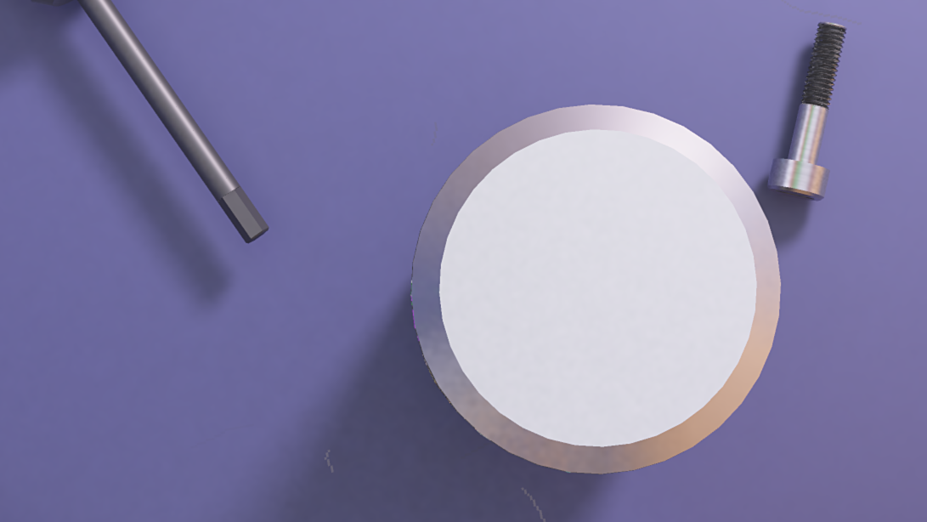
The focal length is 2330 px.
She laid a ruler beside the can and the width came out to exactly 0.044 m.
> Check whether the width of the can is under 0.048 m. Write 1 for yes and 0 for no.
1
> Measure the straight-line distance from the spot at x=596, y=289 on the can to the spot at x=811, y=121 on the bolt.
Straight line: 0.118 m.
